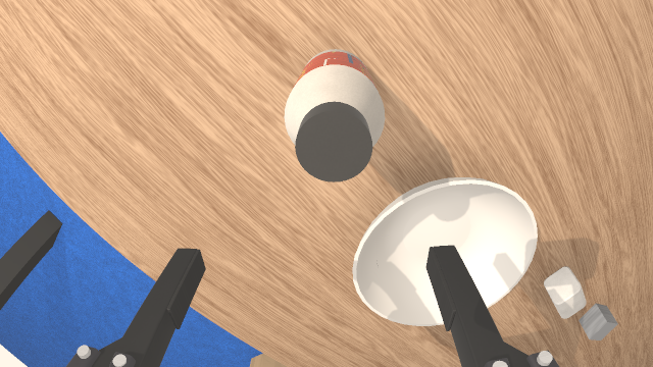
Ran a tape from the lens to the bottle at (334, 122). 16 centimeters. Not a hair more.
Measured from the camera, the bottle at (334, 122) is 16 centimeters away.
